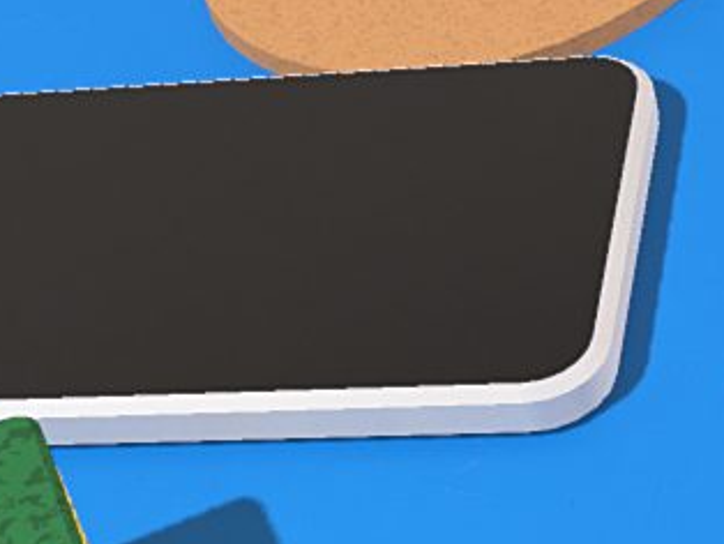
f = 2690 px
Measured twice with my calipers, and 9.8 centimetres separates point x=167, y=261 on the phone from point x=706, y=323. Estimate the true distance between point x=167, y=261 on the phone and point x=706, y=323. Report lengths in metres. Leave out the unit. 0.098
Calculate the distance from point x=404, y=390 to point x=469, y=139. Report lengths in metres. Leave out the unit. 0.066
